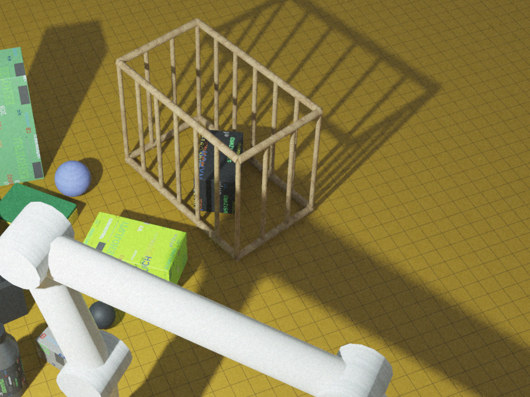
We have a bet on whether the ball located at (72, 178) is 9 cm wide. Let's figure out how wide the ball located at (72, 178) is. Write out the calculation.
Depth ≈ 158.0 cm
Edge pixels: (54, 178), (90, 178)
Size in pixels = 90 − 54 = 36 px
Focal length ≈ 1030 px
Real size = depth × size in pixels ÷ focal length = 158.0 × 36 ÷ 1030 = 5.5 cm
